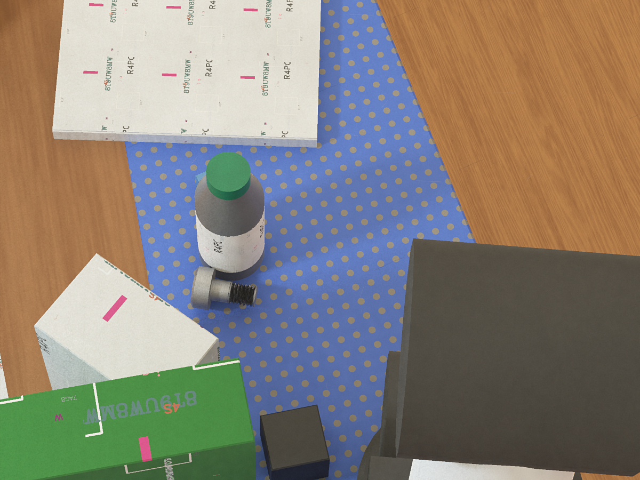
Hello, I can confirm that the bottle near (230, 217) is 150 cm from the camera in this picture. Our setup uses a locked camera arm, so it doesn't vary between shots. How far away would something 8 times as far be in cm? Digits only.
1200
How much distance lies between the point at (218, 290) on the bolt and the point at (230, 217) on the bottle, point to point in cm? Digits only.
8.8
